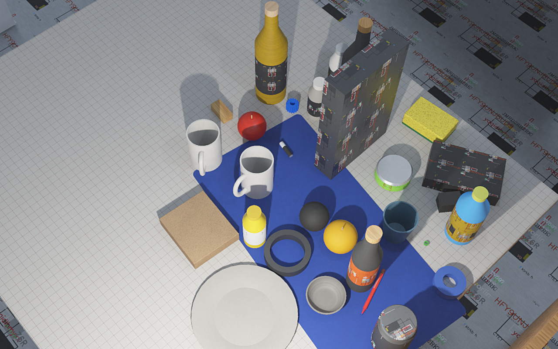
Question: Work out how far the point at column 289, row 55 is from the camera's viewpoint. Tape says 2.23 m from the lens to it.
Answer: 2.23 m.

